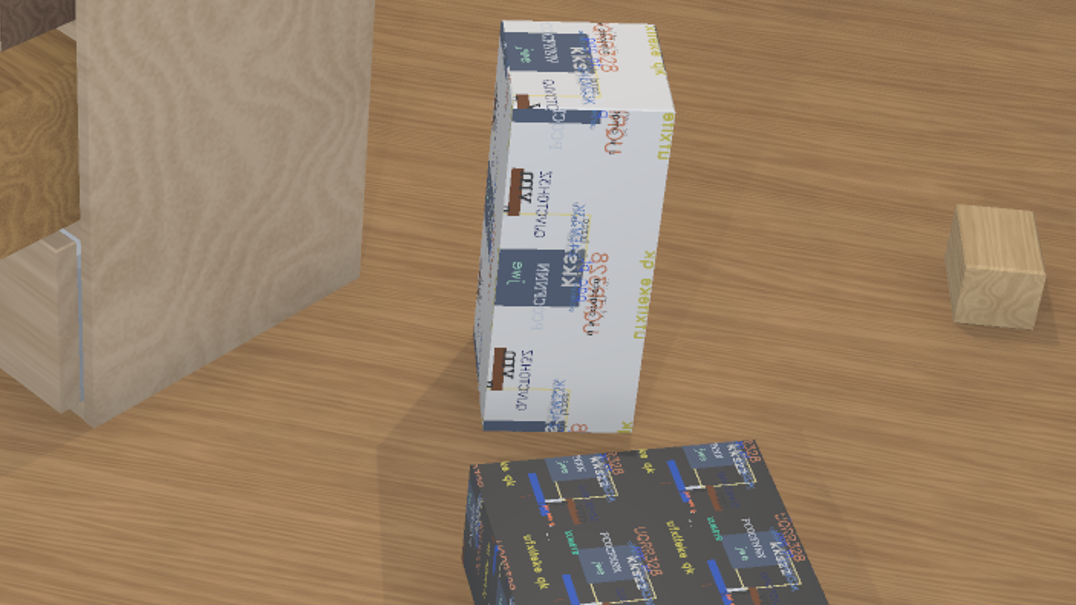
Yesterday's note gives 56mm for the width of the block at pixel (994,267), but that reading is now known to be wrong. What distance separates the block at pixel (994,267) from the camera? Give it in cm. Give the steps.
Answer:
Real size ≈ 5.6 cm
Endpoints: (944, 262), (1044, 272)
Apparent size = √((1044 − 944)² + (272 − 262)²) = 100 px
Focal length ≈ 2510 px
Depth = focal length × real size ÷ apparent size = 2510 × 5.6 ÷ 100 = 140.6 cm
